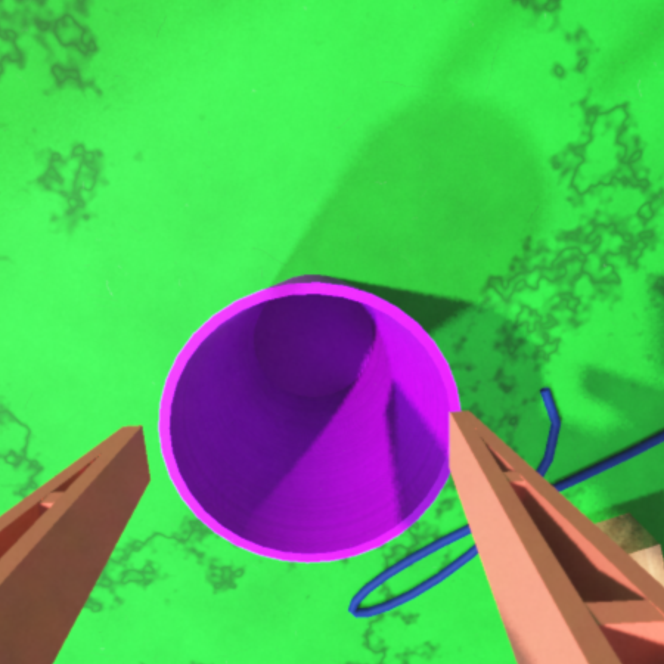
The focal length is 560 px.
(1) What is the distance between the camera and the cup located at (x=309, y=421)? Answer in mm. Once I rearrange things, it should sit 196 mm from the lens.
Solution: 248 mm.
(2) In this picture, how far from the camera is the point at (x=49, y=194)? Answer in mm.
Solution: 248 mm.
